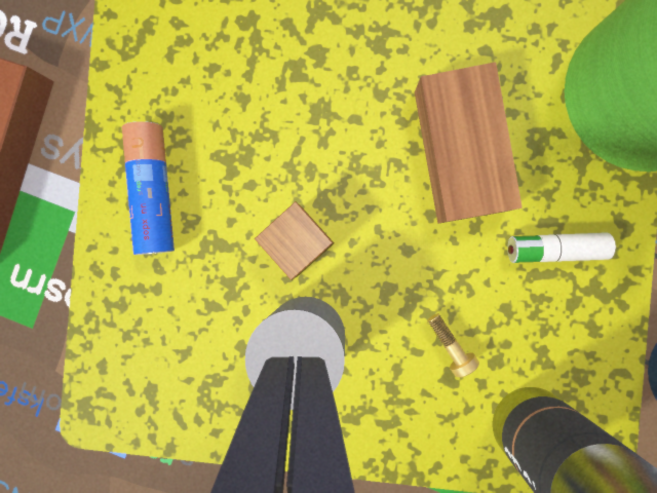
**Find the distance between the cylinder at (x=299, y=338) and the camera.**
It's roughly 7.4 inches from the lens.

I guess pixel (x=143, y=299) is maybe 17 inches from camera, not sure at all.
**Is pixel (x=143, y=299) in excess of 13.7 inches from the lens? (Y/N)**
N

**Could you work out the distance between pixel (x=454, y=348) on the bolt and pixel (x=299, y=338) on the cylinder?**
roughly 3.5 inches

